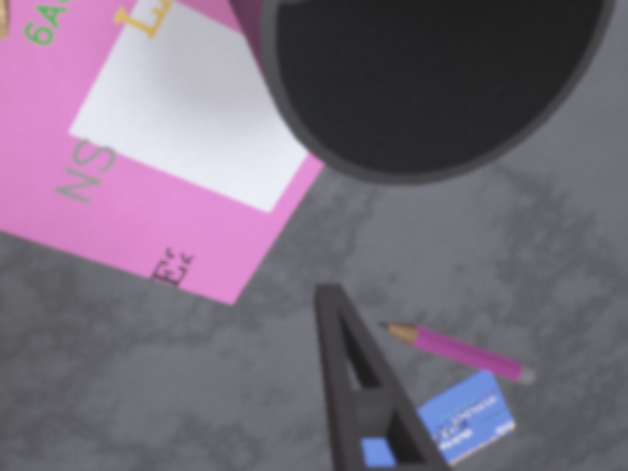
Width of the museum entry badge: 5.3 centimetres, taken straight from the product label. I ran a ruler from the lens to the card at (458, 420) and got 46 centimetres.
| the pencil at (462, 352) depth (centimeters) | 41 |
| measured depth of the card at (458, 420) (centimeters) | 46 |
